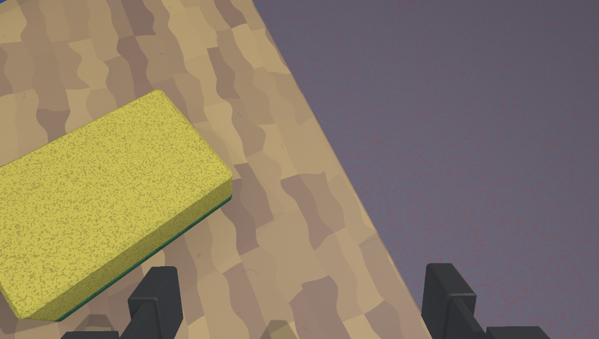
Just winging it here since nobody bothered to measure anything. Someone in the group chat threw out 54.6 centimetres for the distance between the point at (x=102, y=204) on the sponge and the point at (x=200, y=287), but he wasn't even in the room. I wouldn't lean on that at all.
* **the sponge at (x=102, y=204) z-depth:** 17 centimetres
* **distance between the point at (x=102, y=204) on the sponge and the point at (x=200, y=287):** 6.9 centimetres
